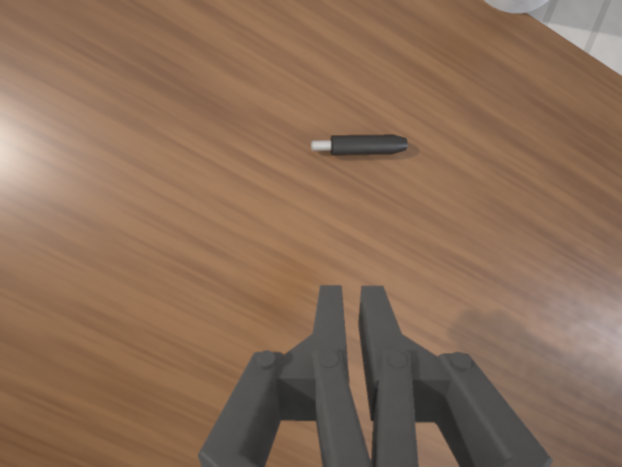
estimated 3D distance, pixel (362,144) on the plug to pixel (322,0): 83mm
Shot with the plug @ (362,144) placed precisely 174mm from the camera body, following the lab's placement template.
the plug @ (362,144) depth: 174mm
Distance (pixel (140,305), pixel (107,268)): 25mm
